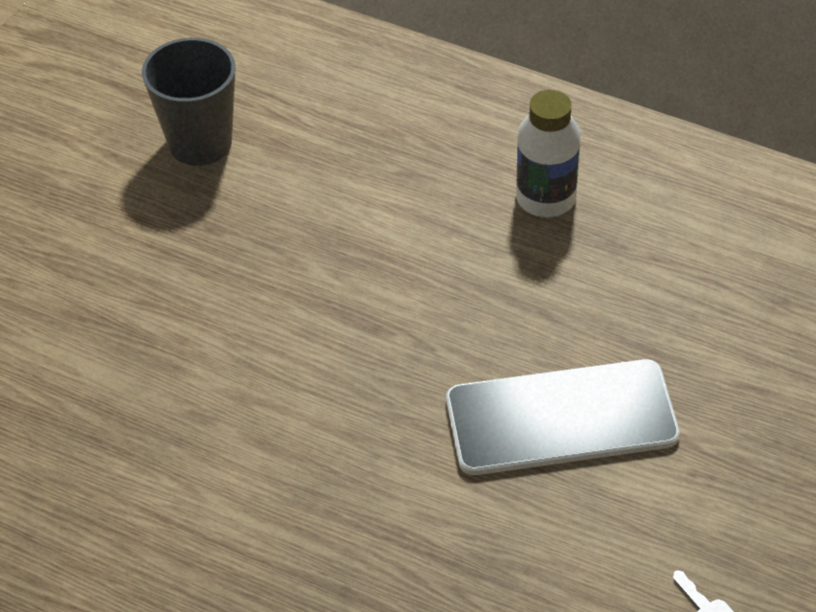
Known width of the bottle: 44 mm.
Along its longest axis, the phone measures 149 mm.
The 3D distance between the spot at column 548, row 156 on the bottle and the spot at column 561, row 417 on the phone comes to 198 mm.
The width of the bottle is 44 mm.
